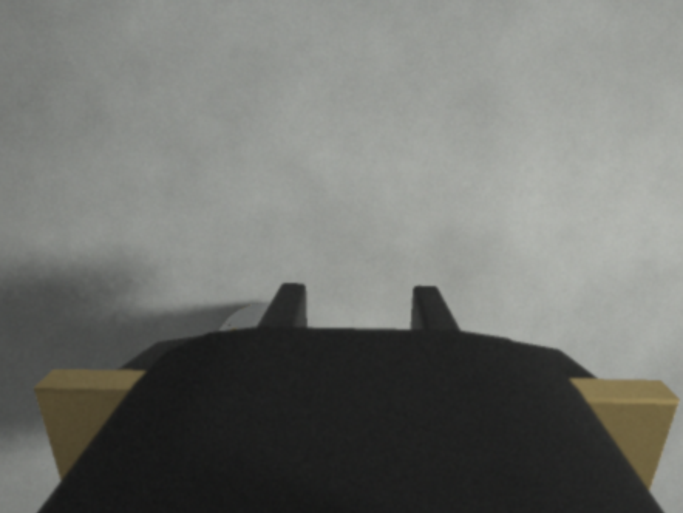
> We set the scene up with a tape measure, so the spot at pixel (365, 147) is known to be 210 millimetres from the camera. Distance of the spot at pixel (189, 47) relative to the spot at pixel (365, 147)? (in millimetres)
Approx. 87 millimetres.
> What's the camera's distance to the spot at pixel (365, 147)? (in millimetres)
210 millimetres.
